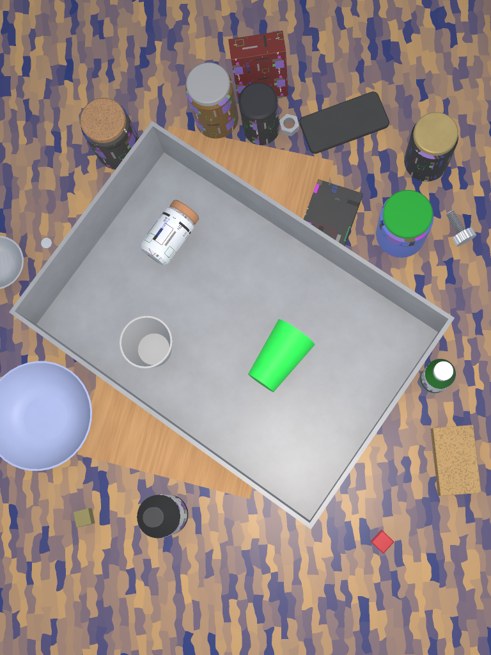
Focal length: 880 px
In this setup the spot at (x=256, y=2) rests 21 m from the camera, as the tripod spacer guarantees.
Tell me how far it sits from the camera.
It looks closer to 1.65 m, so I'd double-check that 21 m.
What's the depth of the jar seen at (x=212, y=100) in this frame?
1.46 m.
